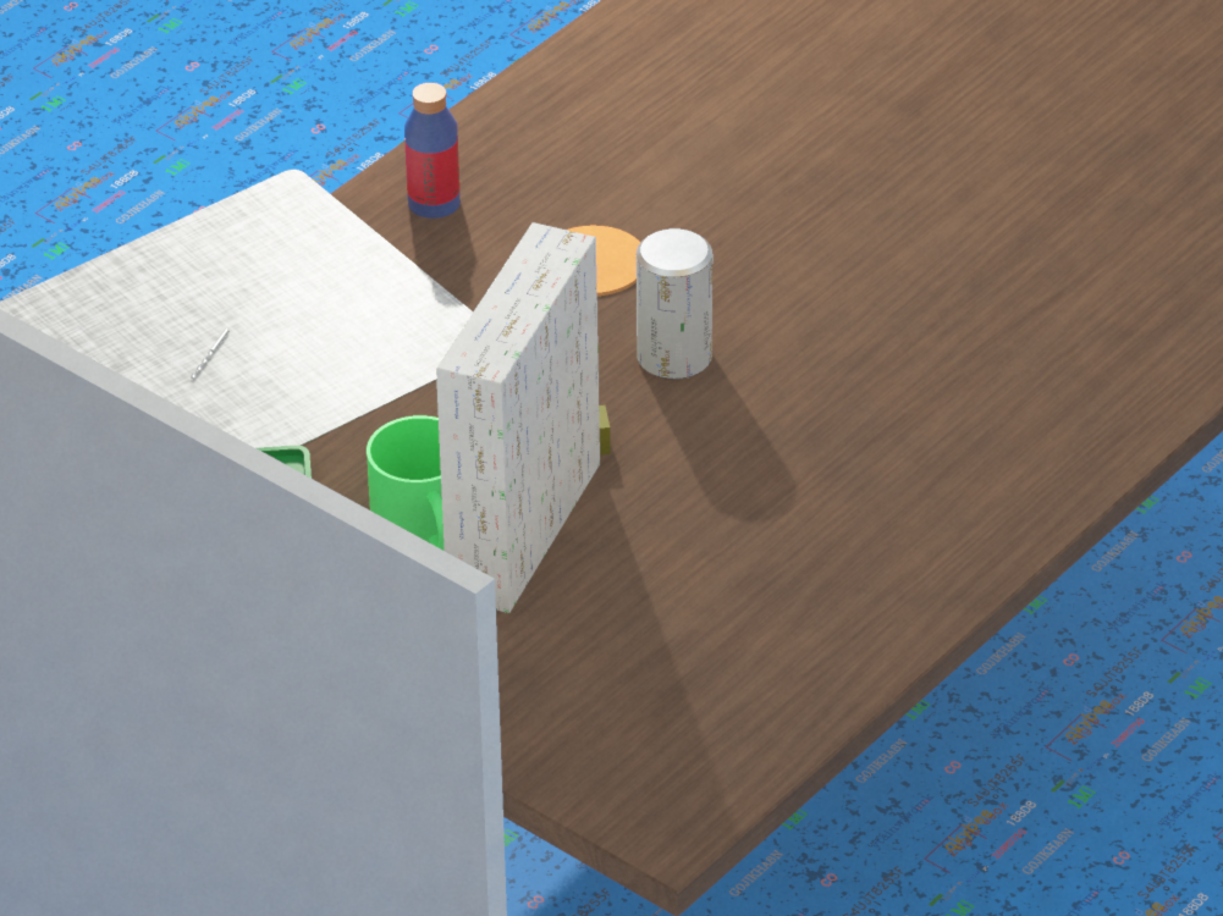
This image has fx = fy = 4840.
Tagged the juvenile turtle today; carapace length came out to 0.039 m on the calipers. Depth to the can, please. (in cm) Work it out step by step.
Actual size ≈ 6.4 cm
Endpoints: (637, 304), (711, 304)
Size in pixels = 711 − 637 = 74 px
Depth = focal length × actual size ÷ size in pixels = 4840 × 6.4 ÷ 74 = 418.6 cm
